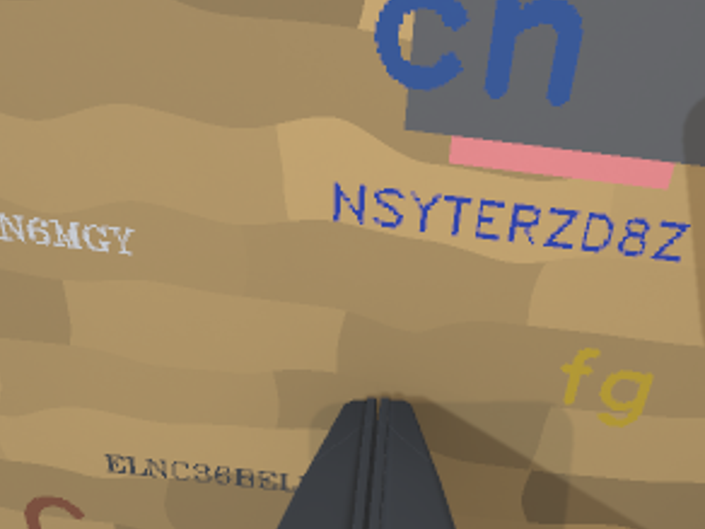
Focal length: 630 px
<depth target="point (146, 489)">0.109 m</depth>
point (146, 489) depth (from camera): 0.109 m.
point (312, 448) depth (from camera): 0.099 m.
